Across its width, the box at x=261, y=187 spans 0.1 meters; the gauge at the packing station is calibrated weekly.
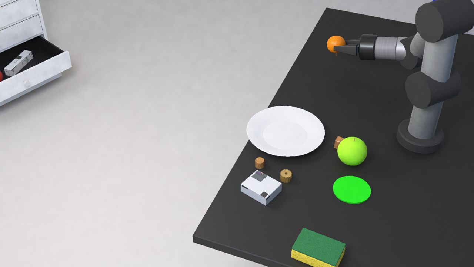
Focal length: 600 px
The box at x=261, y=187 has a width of 0.1 meters.
